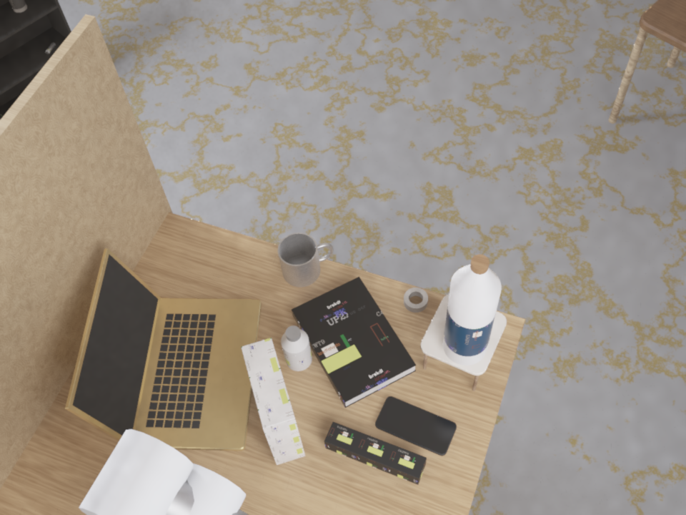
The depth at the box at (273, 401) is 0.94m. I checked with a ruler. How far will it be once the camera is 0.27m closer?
0.67m

